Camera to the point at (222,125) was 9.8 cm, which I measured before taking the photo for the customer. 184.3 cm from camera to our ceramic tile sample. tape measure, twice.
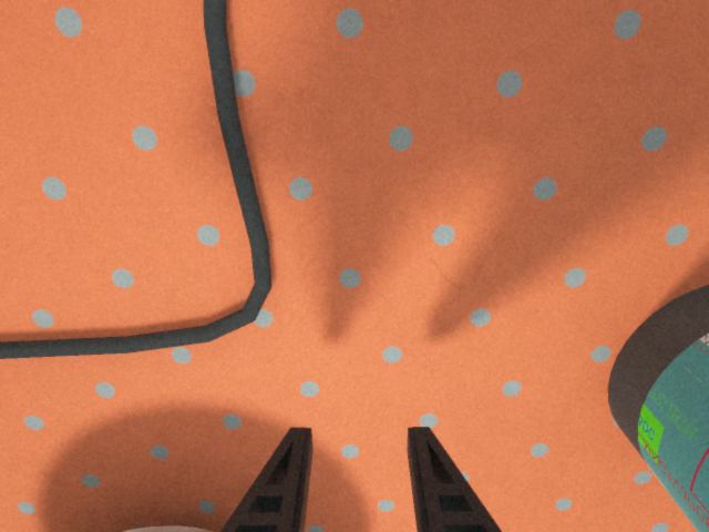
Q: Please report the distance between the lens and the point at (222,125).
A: 9.8 cm
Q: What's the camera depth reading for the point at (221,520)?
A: roughly 15 cm
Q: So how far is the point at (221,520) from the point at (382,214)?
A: roughly 11.4 cm
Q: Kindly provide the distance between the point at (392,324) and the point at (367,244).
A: roughly 2.4 cm
